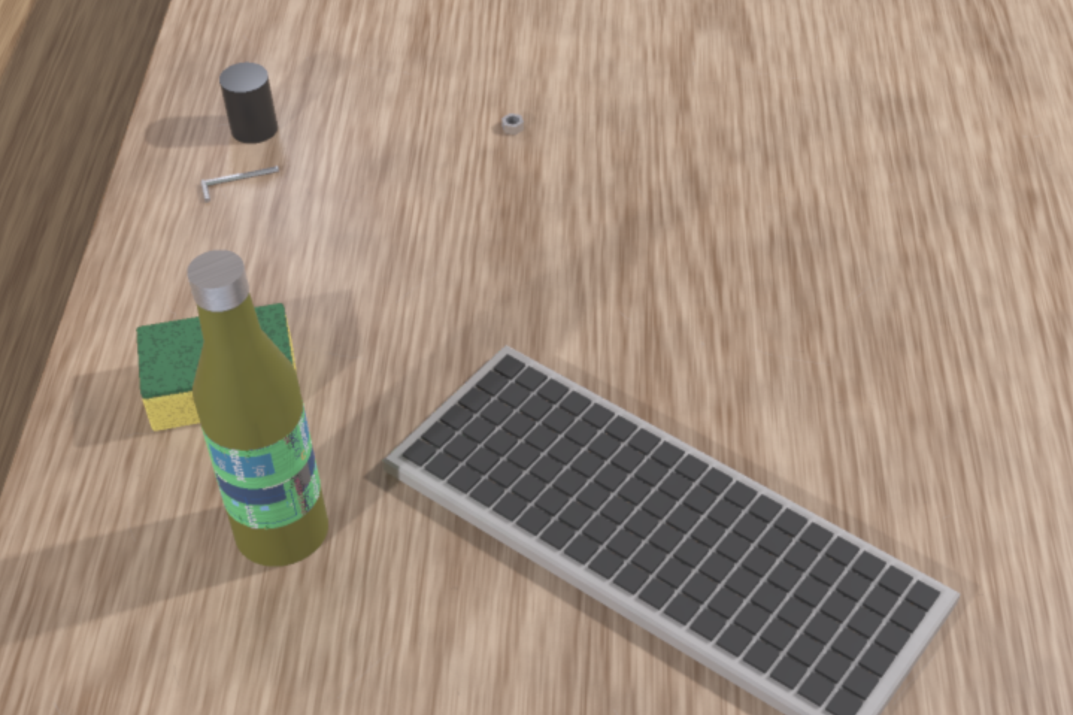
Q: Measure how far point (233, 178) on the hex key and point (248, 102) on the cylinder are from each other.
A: about 6.1 cm
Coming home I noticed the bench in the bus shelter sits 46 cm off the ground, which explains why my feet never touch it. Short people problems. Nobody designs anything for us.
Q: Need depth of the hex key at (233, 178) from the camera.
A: about 123.8 cm
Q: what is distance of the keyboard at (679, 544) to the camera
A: about 99.5 cm
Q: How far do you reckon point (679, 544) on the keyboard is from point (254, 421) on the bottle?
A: about 27.5 cm
